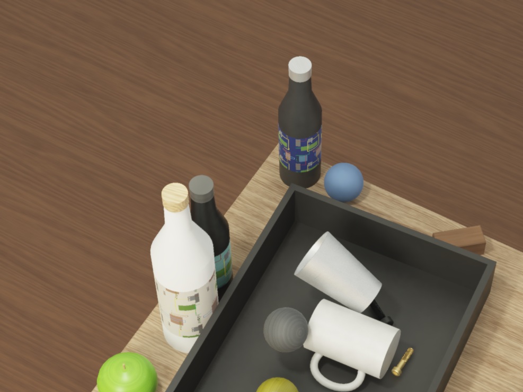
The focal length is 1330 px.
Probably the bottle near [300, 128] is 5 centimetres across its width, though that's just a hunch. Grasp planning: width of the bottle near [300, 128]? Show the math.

Depth ~ 180.8 cm
Edges: (278, 122), (321, 122)
Size in the image = 321 - 278 = 43 px
True size = depth * size in the image / focal length = 180.8 * 43 / 1330 = 5.8 cm
